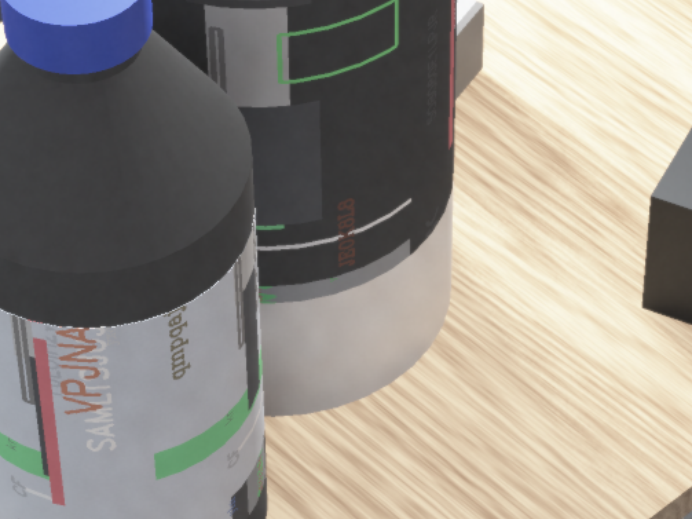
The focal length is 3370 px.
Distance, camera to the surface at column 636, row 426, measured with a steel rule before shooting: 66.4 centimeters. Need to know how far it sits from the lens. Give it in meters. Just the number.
0.664
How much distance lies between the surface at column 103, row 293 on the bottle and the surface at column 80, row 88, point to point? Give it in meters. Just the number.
0.036
